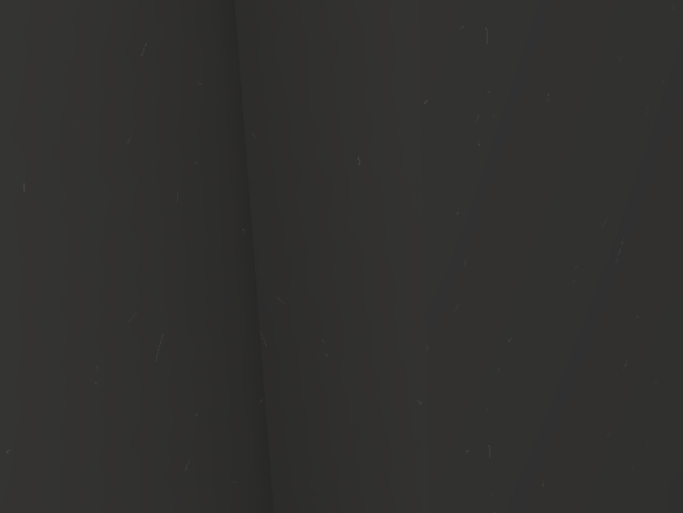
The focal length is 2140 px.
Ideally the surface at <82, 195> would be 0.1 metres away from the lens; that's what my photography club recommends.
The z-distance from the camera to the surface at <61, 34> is 0.215 metres.
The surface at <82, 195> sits 0.225 metres from the camera.
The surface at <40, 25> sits 0.212 metres from the camera.
